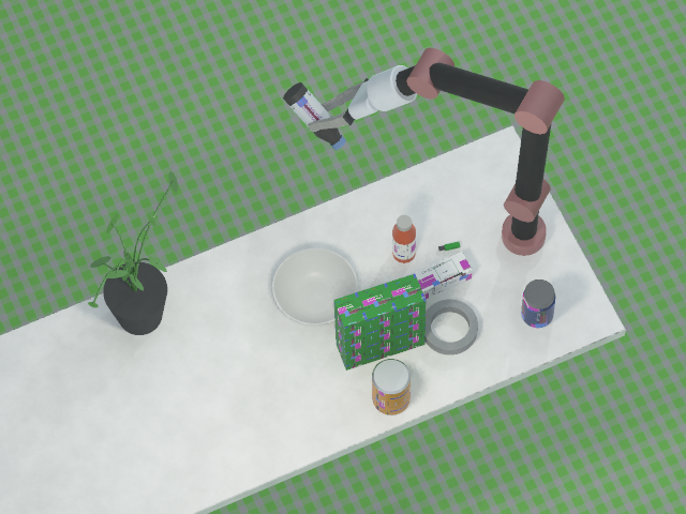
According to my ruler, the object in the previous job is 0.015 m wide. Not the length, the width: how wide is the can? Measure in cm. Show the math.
Depth ≈ 527.0 cm
Opposite edges: (372, 387), (409, 387)
Size in pixels = 409 − 372 = 37 px
Focal length ≈ 2780 px
Physical size = depth × size in pixels ÷ focal length = 527.0 × 37 ÷ 2780 = 7.0 cm
